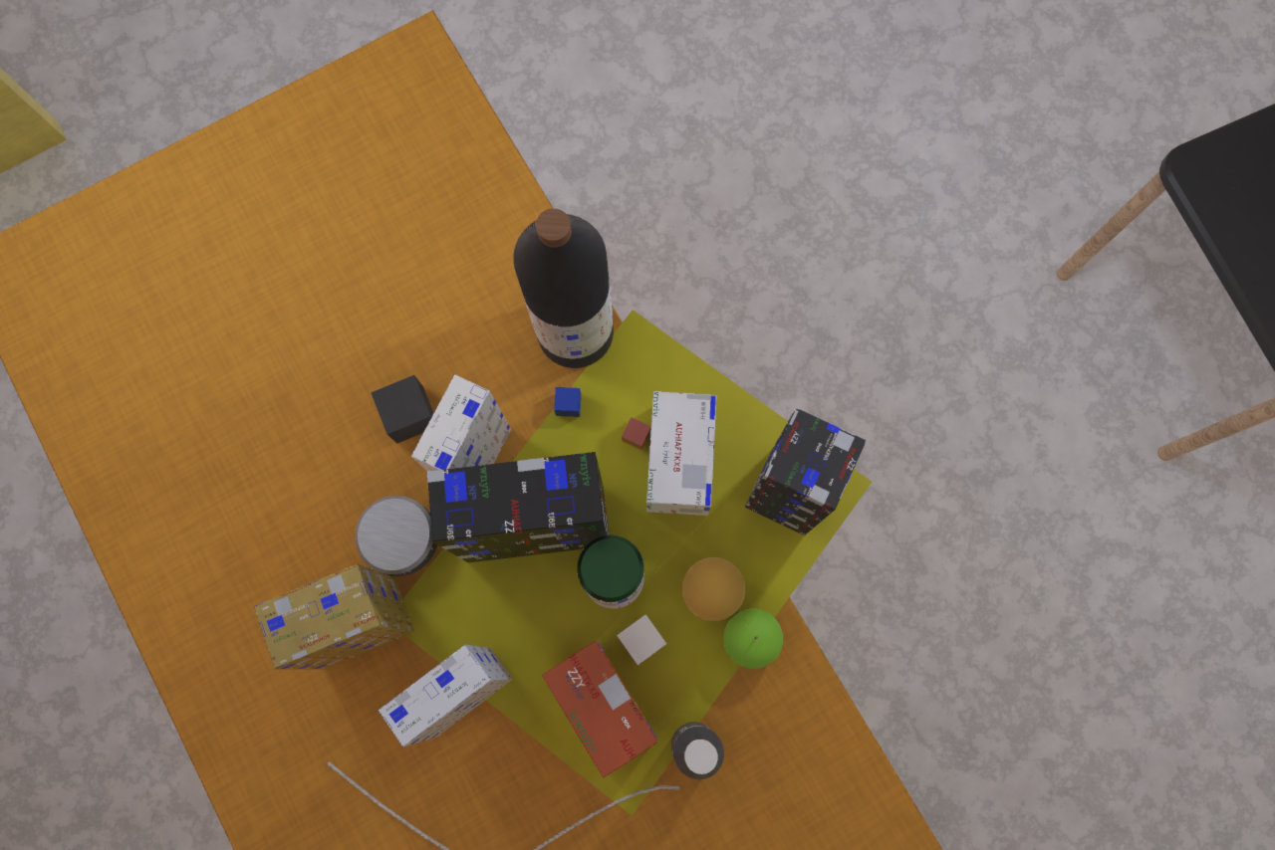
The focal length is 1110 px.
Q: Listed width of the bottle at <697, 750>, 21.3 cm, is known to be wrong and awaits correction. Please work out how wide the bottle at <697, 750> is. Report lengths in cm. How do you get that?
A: Distance from the camera ≈ 104.1 cm
Edge pixels: (676, 761), (719, 739)
Apparent size = √((719 − 676)² + (761 − 739)²) = 48 px
True size = distance from the camera × apparent size ÷ focal length = 104.1 × 48 ÷ 1110 = 4.5 cm
